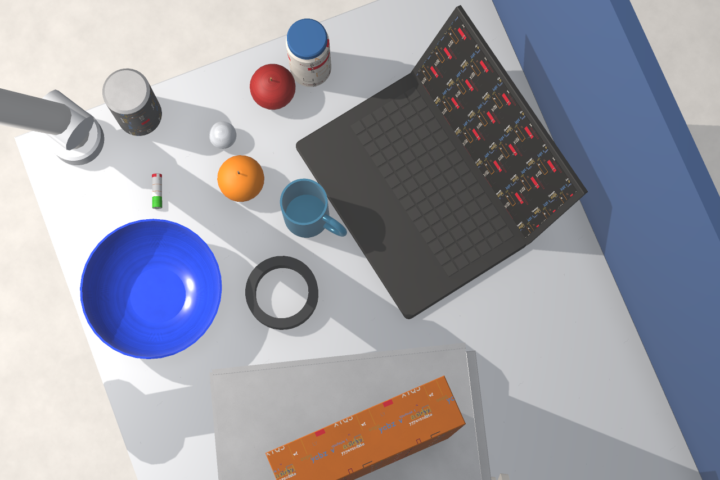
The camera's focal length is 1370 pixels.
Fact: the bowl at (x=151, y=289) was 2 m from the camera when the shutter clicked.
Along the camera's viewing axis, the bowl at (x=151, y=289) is 2 m out.
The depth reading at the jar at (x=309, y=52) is 1.93 m.
